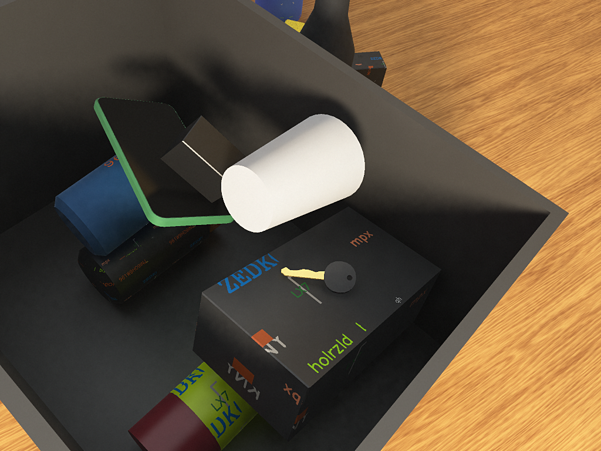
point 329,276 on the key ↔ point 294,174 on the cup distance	8.4 cm
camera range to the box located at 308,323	36.8 cm
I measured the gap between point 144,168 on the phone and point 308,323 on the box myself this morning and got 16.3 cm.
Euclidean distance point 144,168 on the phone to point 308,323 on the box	16.3 cm
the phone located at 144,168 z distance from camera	40.3 cm
